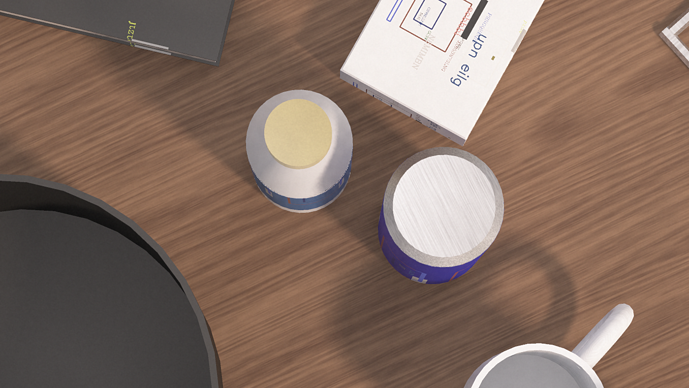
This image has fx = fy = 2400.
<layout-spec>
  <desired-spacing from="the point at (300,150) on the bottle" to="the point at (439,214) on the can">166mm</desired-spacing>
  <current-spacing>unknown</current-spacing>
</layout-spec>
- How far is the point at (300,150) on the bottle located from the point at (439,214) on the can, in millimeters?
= 68
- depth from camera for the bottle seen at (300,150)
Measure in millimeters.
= 1061
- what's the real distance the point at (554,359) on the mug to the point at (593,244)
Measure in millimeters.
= 65
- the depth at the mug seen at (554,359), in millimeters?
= 1156
